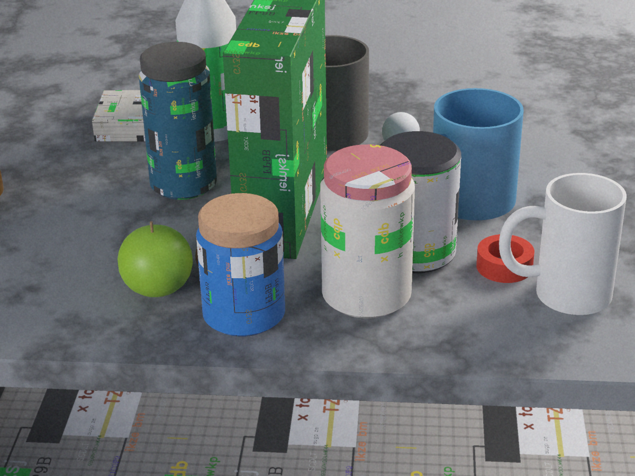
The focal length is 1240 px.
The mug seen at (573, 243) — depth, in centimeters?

around 102.3 cm

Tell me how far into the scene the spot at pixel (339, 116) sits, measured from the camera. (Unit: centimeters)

around 129 cm

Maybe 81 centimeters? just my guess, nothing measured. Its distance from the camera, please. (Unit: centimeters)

around 129 cm

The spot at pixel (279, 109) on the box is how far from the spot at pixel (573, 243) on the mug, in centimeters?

around 27.2 cm

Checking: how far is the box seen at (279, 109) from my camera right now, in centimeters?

around 105.7 cm

